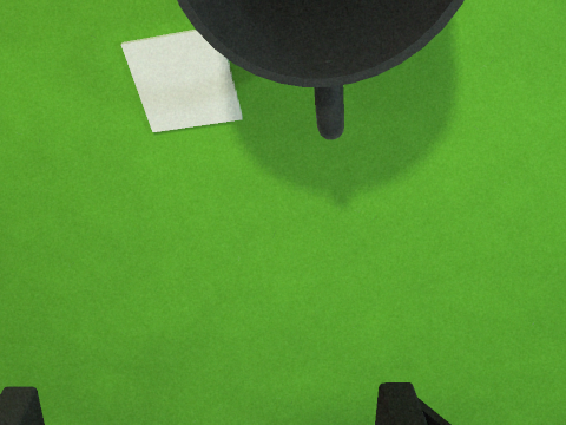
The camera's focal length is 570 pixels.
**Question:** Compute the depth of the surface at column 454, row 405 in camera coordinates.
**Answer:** around 423 mm

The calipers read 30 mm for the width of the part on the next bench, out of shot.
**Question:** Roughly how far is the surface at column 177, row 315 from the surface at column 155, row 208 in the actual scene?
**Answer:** around 91 mm

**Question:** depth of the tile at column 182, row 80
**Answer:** around 272 mm

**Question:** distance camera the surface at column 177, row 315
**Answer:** around 381 mm

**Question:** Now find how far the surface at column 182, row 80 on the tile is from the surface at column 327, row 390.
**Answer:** around 257 mm

